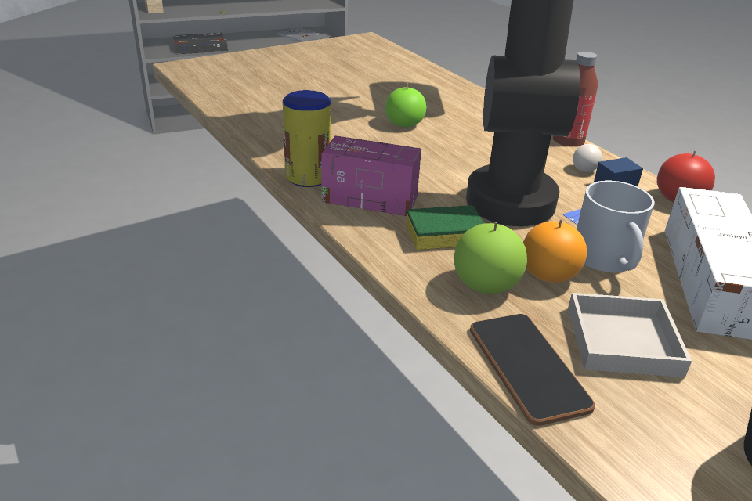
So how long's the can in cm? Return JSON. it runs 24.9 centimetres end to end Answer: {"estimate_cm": 24.9}
